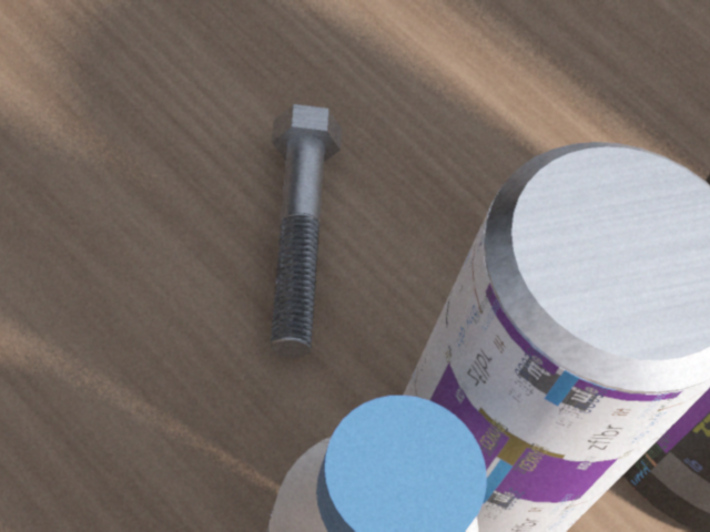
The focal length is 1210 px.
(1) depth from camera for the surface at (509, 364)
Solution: 223 mm.
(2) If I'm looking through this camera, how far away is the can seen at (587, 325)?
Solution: 212 mm.
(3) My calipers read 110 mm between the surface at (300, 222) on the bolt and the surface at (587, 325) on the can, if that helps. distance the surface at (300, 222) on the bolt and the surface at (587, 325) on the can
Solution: 110 mm.
